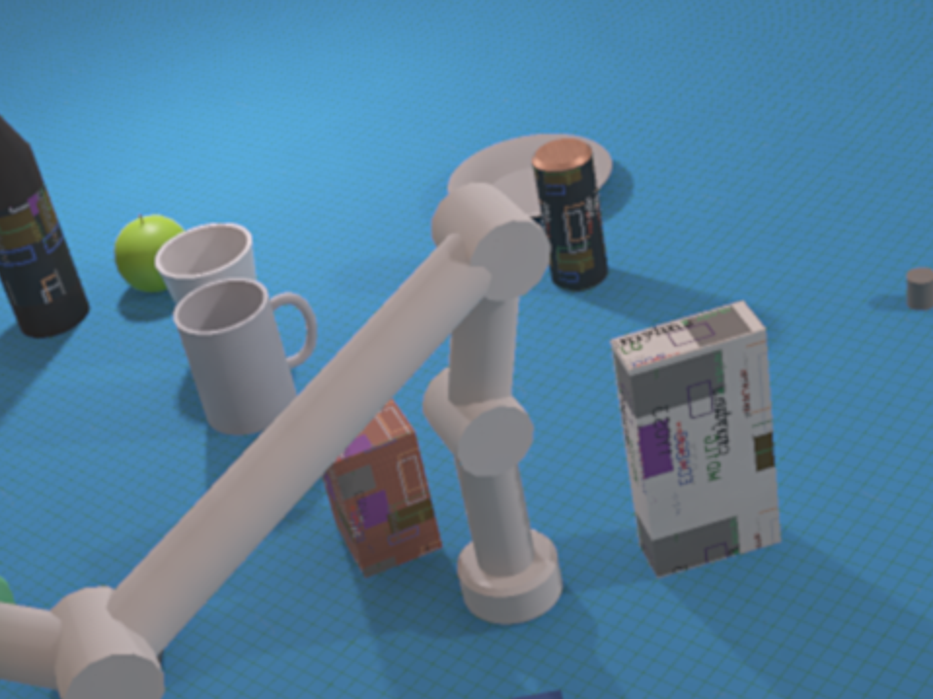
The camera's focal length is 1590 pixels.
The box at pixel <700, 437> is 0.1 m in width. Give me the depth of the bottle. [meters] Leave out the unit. 1.52
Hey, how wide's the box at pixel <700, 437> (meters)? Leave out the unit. 0.1
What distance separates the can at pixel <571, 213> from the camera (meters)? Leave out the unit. 1.399
